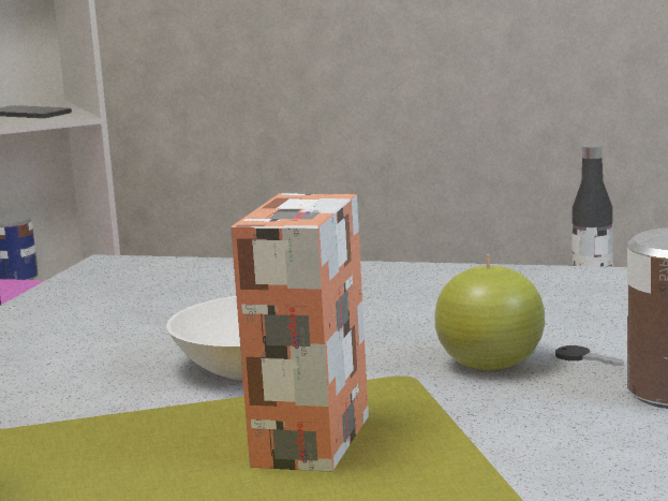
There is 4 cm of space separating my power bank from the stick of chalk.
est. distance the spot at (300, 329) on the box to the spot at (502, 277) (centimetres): 21
